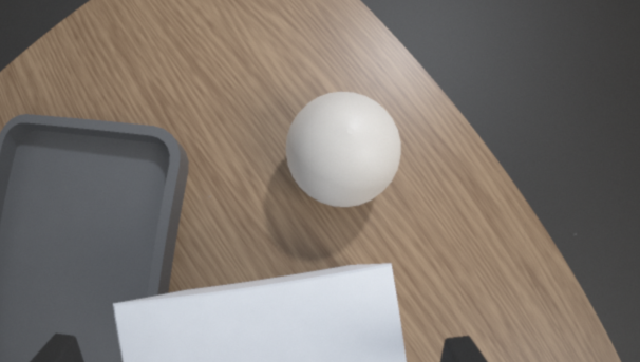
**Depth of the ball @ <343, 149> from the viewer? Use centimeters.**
16.8 cm

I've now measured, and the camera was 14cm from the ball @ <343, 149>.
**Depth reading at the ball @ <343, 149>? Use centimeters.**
14 cm

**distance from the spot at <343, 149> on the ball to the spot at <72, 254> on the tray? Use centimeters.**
13.3 cm

